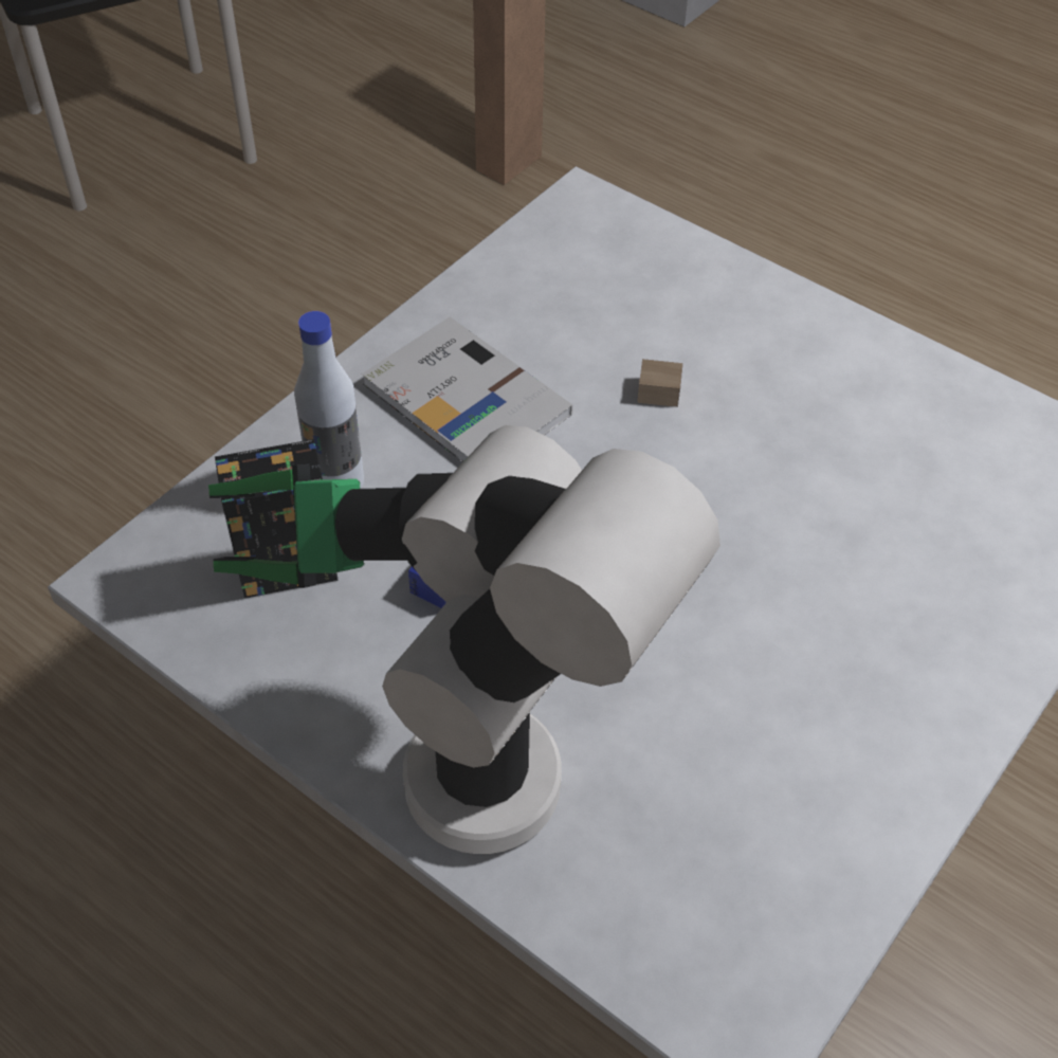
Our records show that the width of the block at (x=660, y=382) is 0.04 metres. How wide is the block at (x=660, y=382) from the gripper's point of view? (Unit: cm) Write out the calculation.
Real size = 4.0 cm (your figure)
No estimate is needed, so the answer is 4.0 cm.
